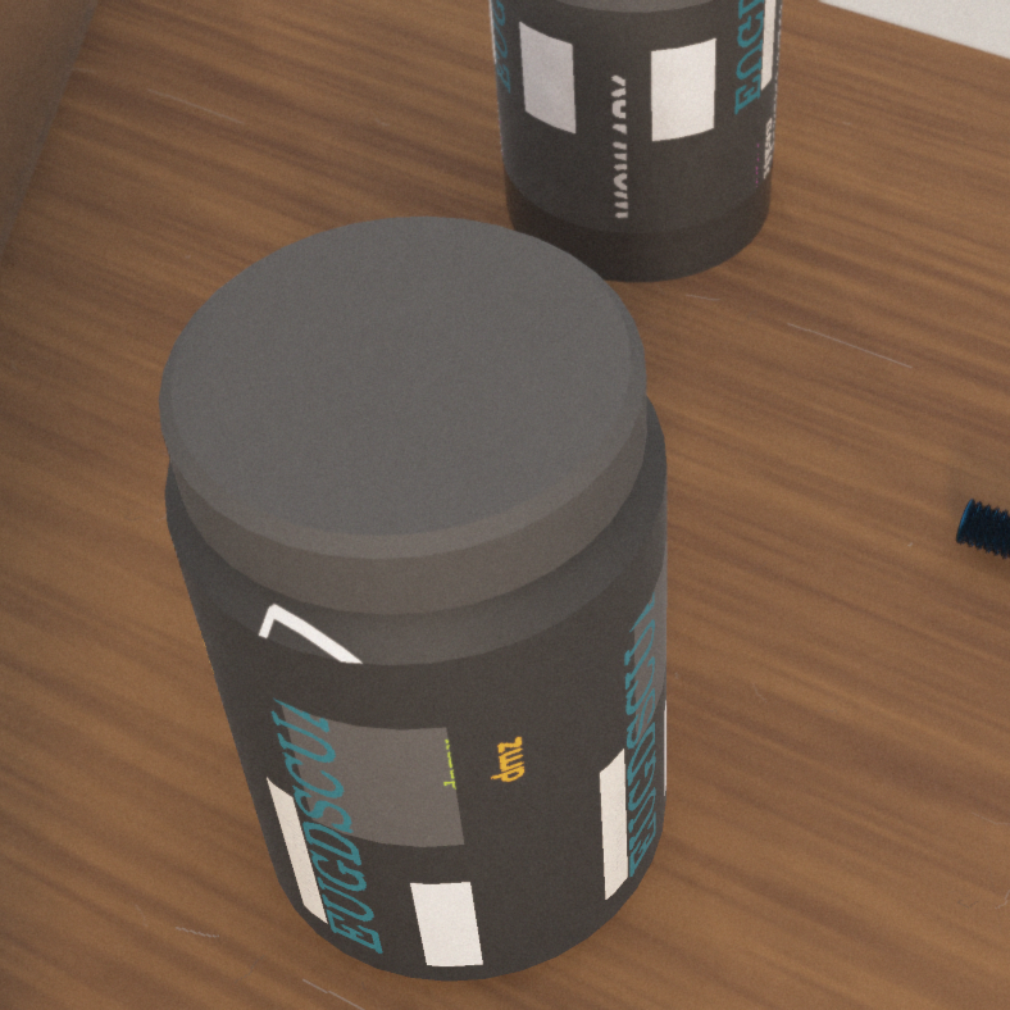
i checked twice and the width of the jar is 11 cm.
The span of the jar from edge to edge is 11 cm.
